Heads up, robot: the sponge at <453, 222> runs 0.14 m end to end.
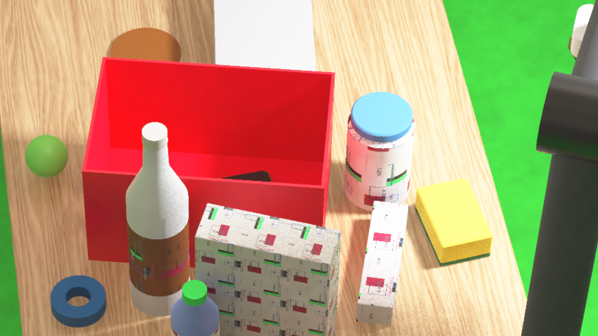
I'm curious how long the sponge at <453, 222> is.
0.14 m
